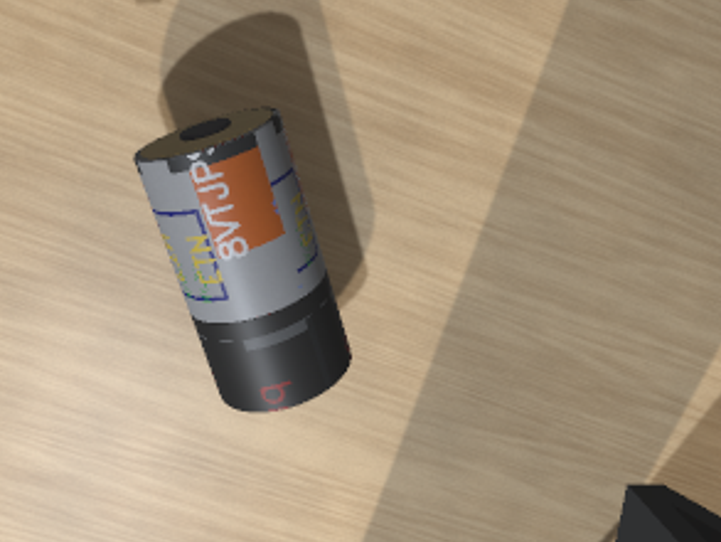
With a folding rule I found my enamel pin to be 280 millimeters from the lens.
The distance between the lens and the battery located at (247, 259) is 155 millimeters.
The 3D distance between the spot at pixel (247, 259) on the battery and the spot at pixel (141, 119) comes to 47 millimeters.
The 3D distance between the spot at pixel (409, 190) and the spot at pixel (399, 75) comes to 29 millimeters.
